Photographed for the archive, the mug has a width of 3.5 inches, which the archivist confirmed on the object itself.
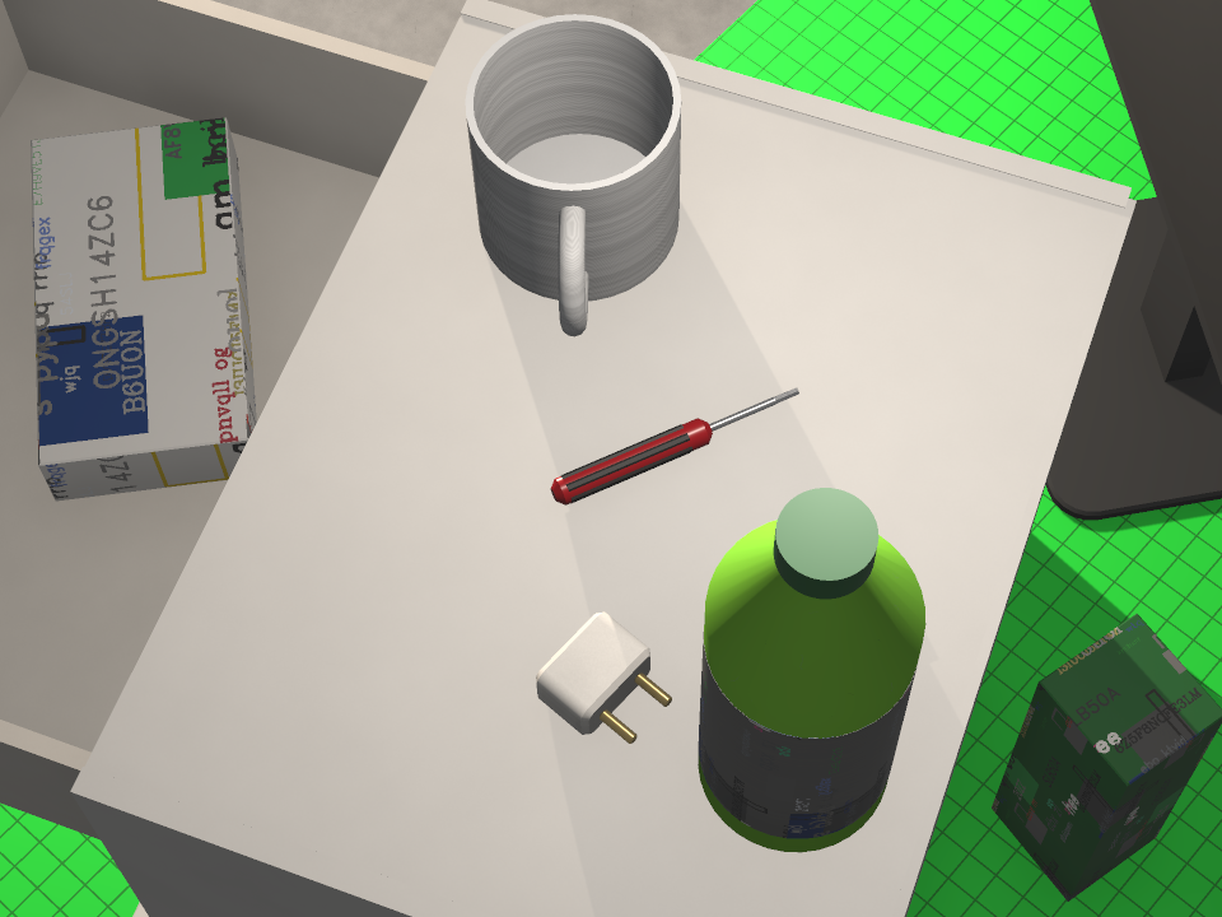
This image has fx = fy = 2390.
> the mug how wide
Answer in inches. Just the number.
3.5
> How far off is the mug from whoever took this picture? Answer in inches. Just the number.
44
